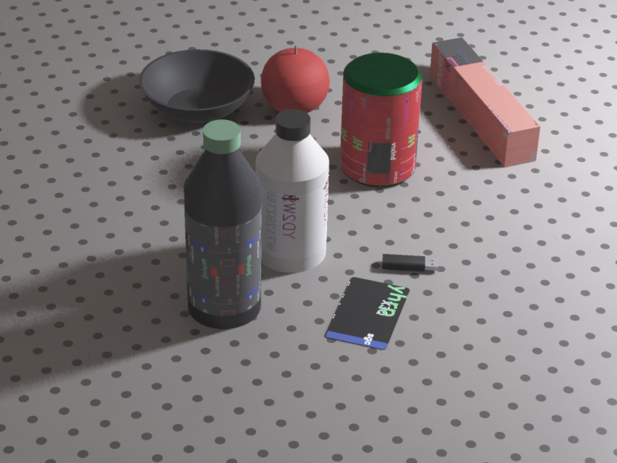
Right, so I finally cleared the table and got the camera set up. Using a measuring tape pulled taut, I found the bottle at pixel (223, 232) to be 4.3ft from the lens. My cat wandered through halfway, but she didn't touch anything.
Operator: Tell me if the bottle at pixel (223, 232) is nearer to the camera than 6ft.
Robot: Yes.
